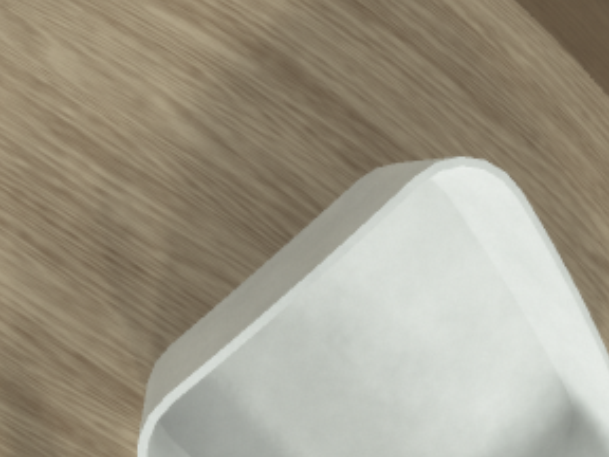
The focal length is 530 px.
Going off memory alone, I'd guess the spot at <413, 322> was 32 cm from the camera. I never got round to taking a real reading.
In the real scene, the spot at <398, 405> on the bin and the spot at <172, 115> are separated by 22 cm, point to point.
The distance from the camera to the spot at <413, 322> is 31 cm.
